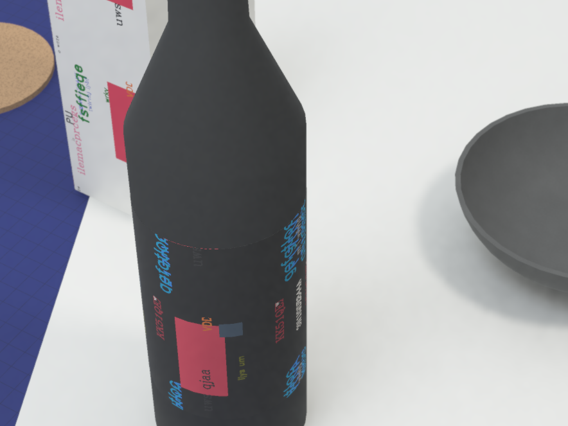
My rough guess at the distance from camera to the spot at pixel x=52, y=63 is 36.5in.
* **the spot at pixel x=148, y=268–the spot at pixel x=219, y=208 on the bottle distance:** 2.4in
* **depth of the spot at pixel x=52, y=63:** 36.7in
